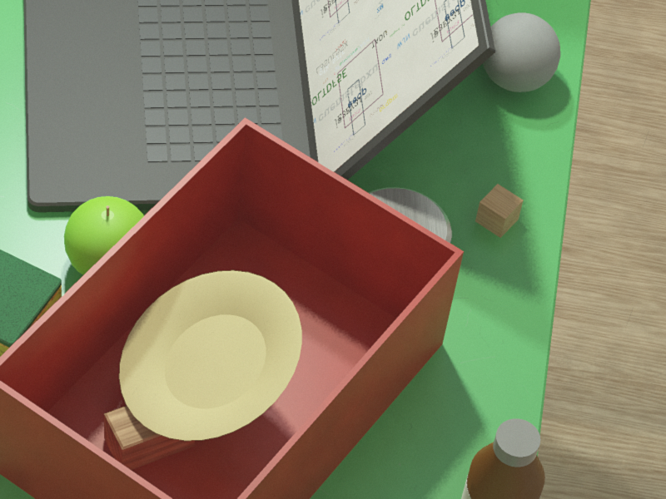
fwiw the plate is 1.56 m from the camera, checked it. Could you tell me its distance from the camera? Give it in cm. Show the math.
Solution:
Distance from the camera ≈ 156.0 cm (as stated)
So the depth is 156.0 cm.
